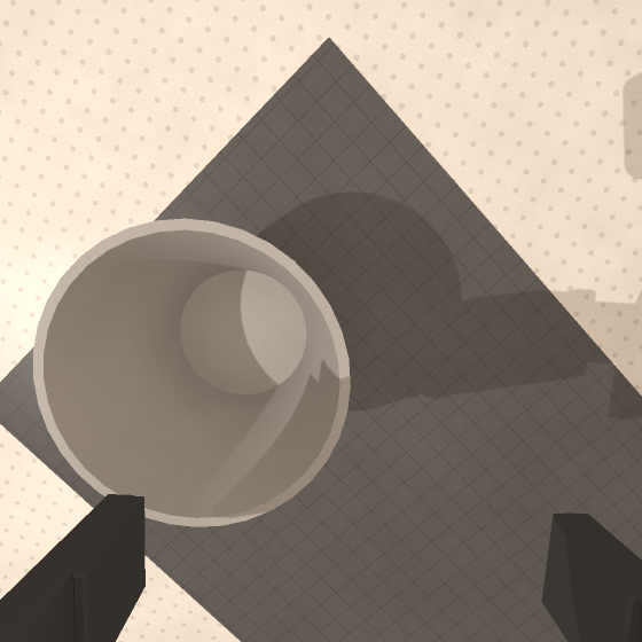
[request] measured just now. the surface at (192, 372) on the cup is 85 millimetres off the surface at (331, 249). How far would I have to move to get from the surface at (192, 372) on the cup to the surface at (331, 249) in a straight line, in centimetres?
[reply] 8.5
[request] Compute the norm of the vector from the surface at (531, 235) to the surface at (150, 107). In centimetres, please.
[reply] 17.5
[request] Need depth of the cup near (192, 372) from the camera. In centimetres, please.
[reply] 19.2
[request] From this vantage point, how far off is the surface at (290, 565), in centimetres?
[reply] 21.4
